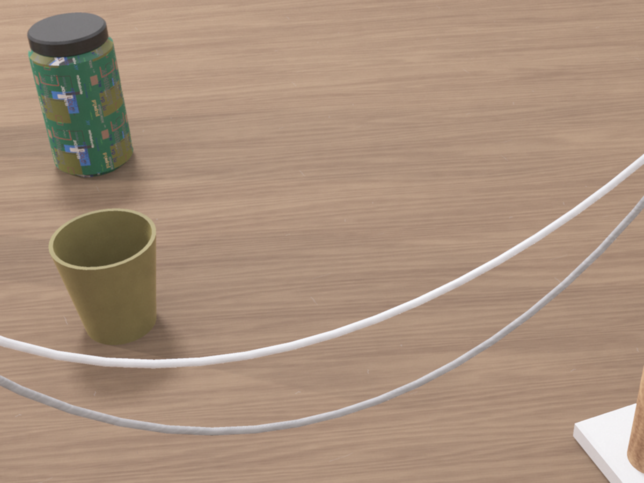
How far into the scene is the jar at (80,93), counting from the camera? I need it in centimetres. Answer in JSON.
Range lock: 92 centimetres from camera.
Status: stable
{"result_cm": 92}
